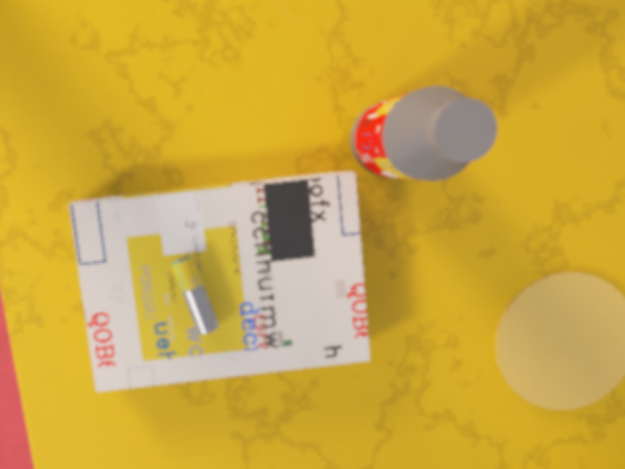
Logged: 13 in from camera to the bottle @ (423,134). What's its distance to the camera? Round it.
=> 13 in
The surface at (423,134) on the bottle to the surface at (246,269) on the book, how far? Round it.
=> 6 in
